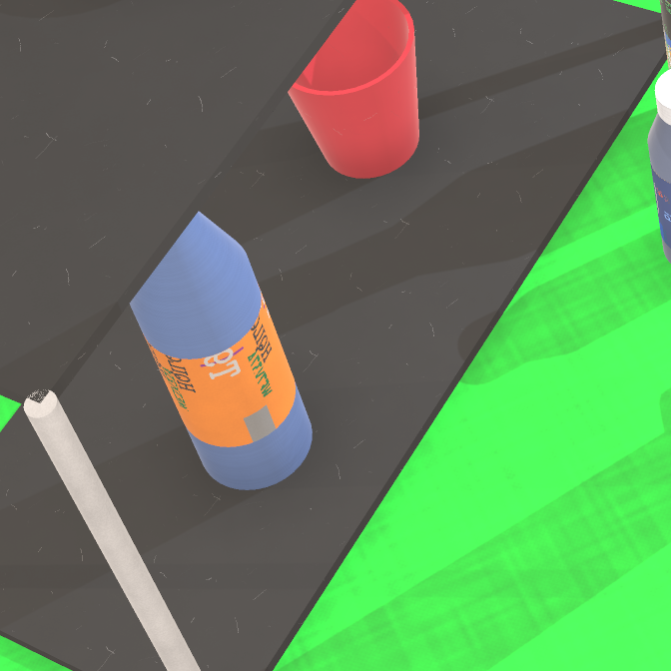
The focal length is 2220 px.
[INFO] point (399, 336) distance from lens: 46.3 inches
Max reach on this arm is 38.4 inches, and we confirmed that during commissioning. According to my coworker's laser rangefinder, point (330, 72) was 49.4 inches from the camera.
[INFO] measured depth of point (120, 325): 48.1 inches
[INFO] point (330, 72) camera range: 49.4 inches
